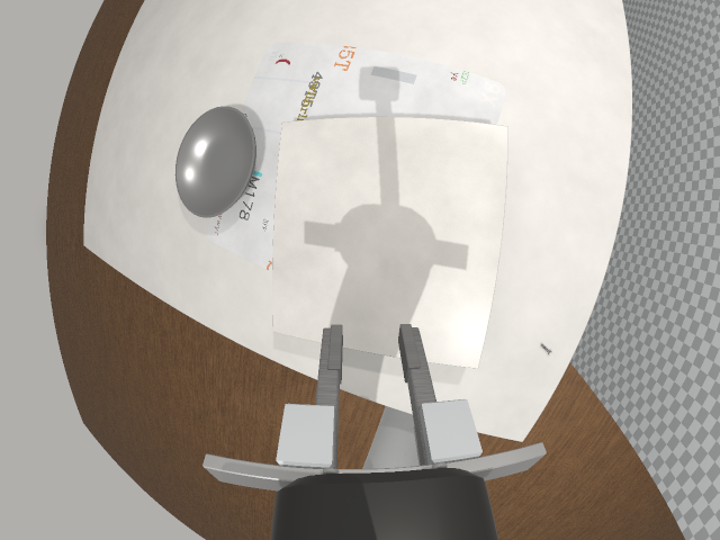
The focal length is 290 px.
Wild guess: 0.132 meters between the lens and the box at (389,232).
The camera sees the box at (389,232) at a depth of 0.242 meters.
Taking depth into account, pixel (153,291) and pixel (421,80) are 0.509 meters apart.
